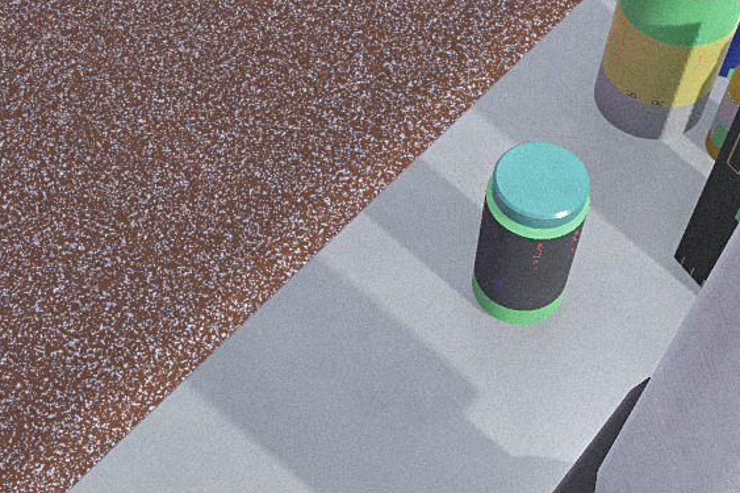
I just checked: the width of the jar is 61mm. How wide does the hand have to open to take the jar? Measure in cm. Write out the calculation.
True size = 6.1 cm (your figure)
No estimate is needed, so the answer is 6.1 cm.
